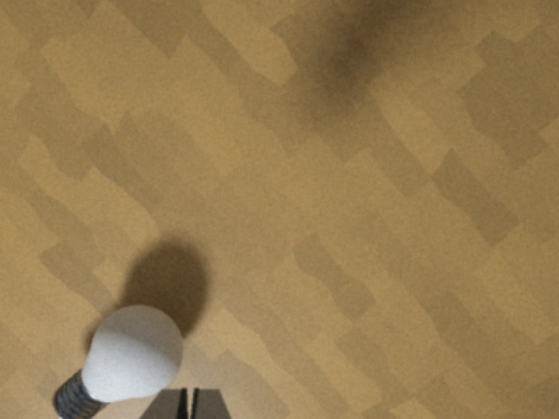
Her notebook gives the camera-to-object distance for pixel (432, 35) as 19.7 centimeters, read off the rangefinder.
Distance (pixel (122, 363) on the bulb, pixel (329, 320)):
8.9 centimeters.
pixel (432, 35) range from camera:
19.7 centimeters.
